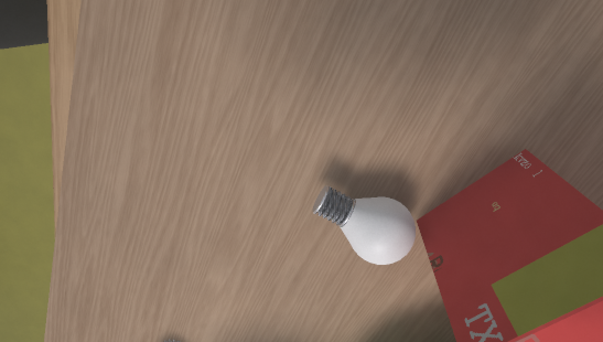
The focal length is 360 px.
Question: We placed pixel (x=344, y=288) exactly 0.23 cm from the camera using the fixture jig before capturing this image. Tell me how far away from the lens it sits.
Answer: About 0.234 m, going by the photo. Is 0.23 cm a typo?

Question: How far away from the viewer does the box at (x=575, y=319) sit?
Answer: 0.106 m

